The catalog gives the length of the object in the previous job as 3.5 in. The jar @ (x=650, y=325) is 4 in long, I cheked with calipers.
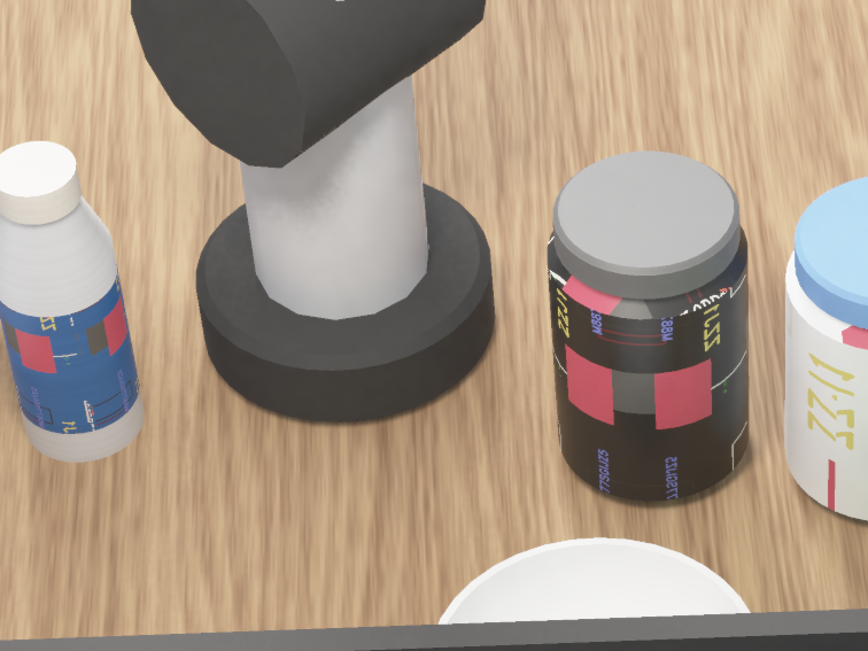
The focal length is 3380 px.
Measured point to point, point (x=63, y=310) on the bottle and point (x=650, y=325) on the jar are 7 in apart.
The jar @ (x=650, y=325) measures 2 in across.
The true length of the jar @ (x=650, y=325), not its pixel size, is 4 in.
